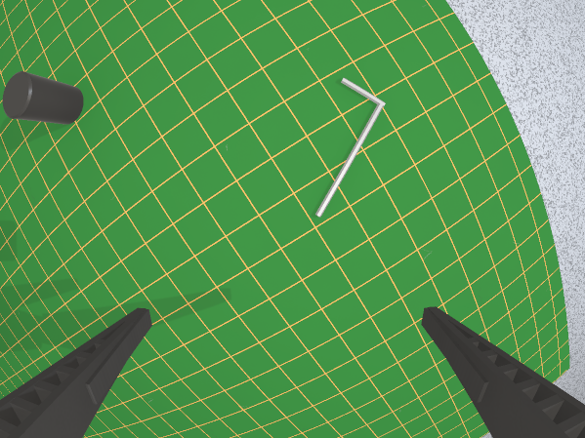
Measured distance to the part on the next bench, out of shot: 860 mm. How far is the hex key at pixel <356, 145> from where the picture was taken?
152 mm.
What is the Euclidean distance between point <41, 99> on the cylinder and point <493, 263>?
266 mm.
